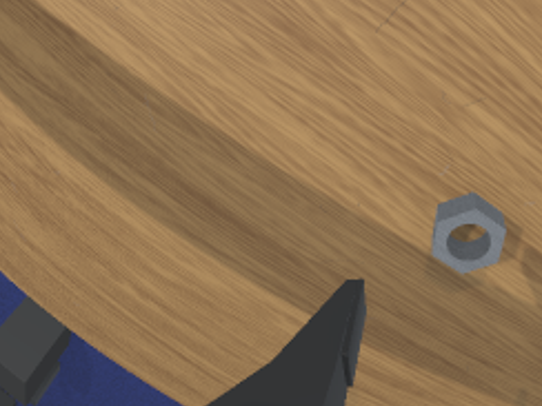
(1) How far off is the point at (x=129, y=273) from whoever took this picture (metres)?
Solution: 0.305 m
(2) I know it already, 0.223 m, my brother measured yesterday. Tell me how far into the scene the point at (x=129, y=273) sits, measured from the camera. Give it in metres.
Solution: 0.223 m
